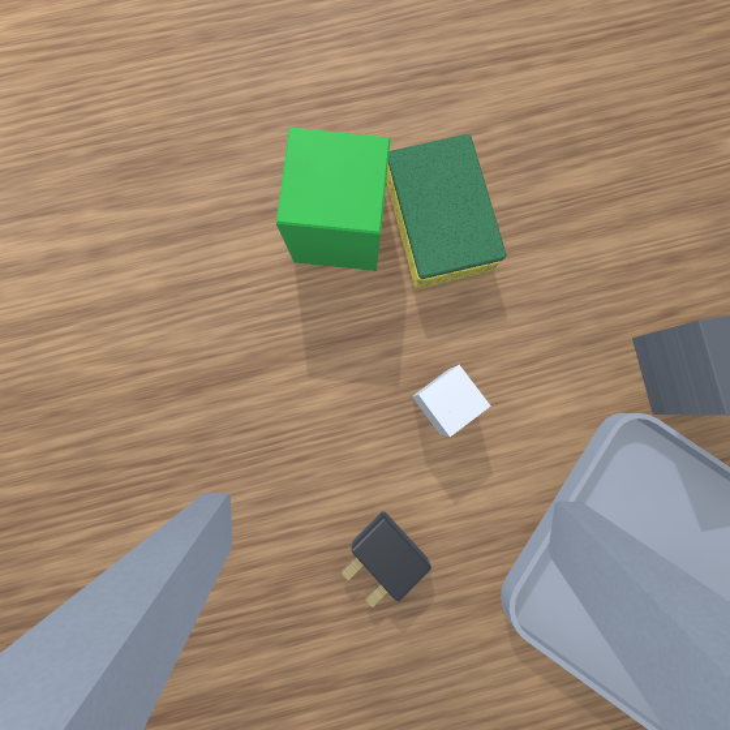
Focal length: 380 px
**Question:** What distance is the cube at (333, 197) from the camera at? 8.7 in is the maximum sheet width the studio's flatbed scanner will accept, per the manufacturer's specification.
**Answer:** 8.5 in.

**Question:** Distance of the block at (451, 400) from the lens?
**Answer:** 9.1 in.

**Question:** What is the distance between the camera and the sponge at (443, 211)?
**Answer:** 9.8 in.

